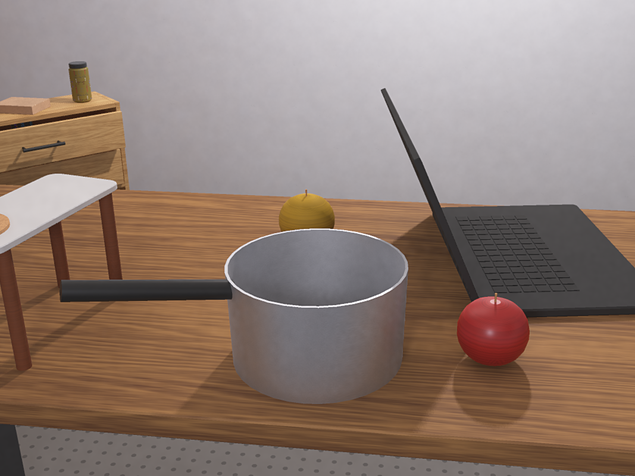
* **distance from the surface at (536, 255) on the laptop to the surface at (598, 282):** 10.6 cm
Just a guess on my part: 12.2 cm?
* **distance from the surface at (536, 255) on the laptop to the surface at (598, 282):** 10.6 cm
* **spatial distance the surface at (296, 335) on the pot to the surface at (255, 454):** 139 cm
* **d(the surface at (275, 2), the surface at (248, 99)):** 45.6 cm
